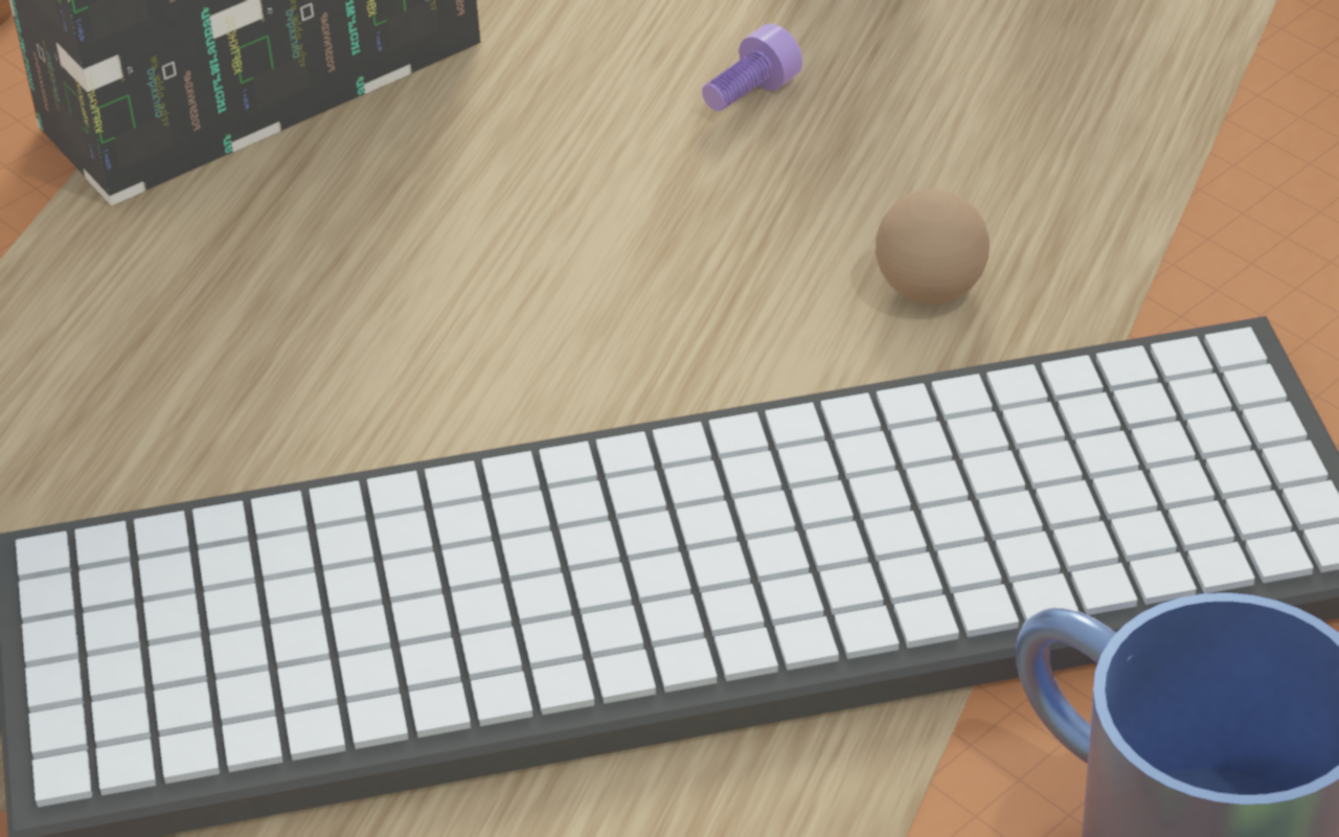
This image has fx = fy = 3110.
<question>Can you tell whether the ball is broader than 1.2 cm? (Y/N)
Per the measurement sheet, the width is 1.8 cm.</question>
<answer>Y</answer>
